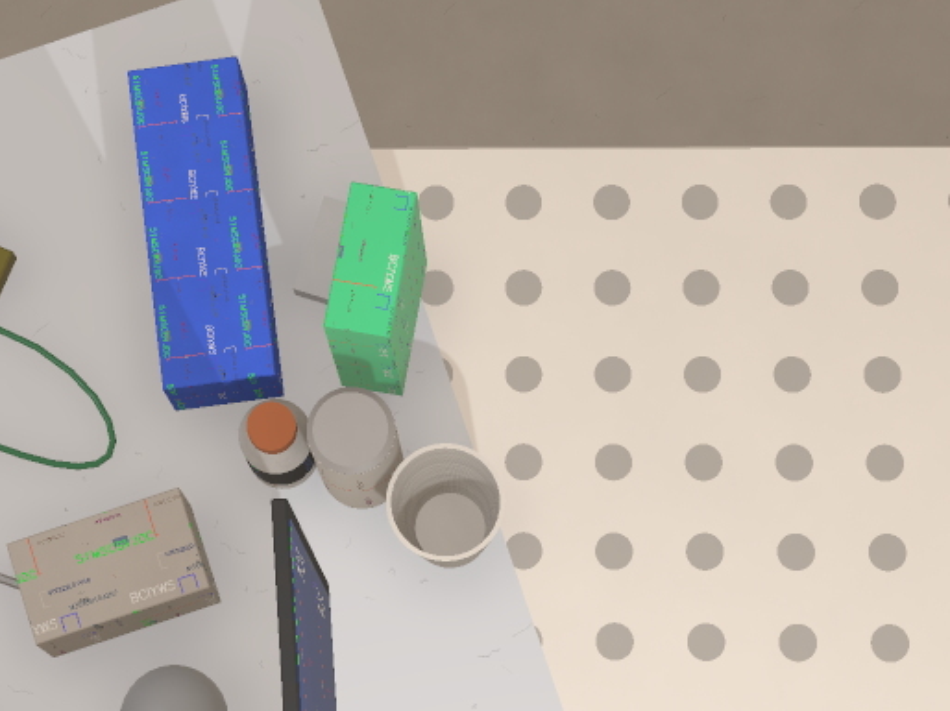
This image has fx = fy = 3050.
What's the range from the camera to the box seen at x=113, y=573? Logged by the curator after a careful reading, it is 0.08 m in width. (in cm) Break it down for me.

True span = 8.0 cm (your figure)
Edges: (93, 515), (132, 631)
Span in pixels = √((132 - 93)² + (631 - 515)²) = 122 px
Depth = focal length × true span / span in pixels = 3050 × 8.0 / 122 = 200.0 cm
